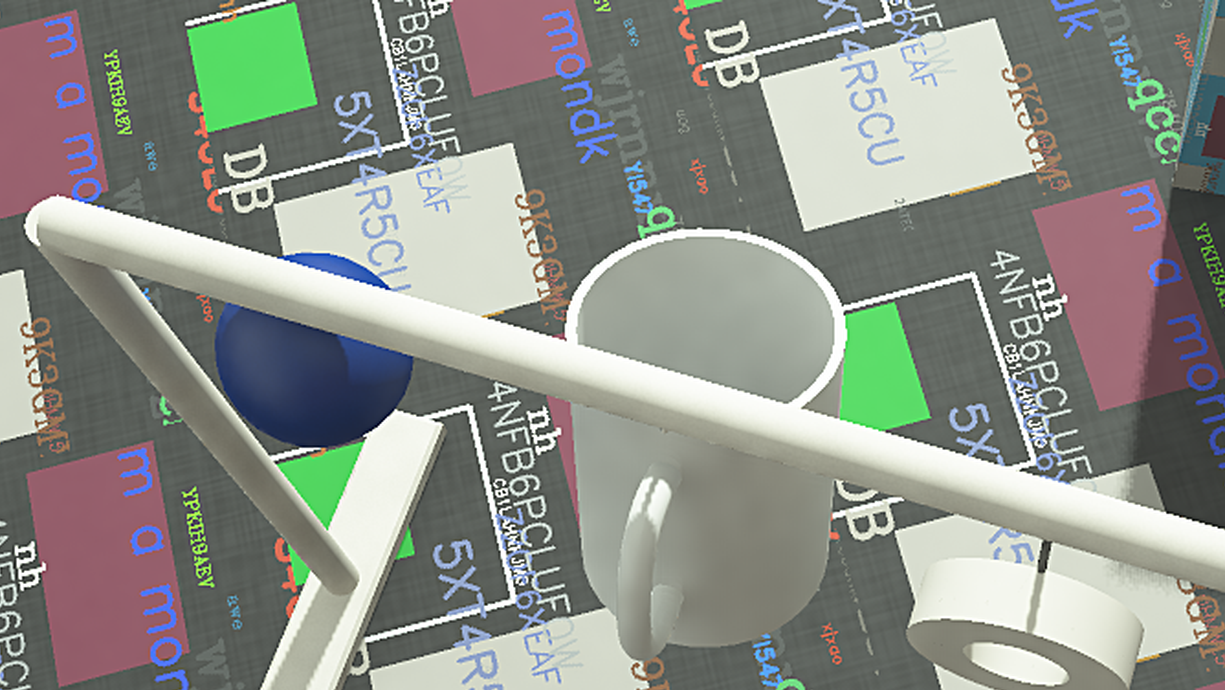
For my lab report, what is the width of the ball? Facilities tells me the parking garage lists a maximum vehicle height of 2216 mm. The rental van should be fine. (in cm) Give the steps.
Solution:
Distance ≈ 58.5 cm
Edges: (216, 360), (392, 412)
Size in the image = √((392 - 216)² + (412 - 360)²) = 184 px
Focal length ≈ 2050 px
Physical size = distance × size in the image / focal length = 58.5 × 184 / 2050 = 5.3 cm
